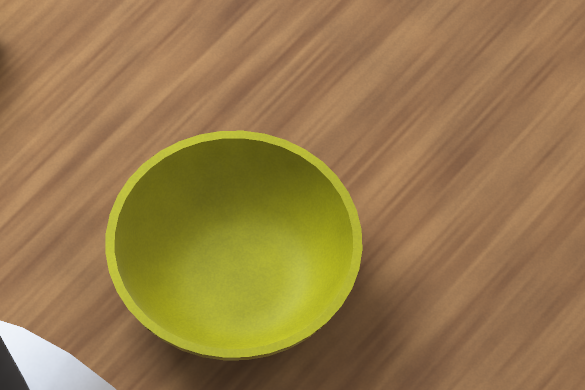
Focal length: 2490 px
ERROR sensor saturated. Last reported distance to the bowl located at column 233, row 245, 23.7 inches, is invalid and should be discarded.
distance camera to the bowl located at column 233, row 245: 33.1 inches
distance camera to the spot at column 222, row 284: 32.8 inches
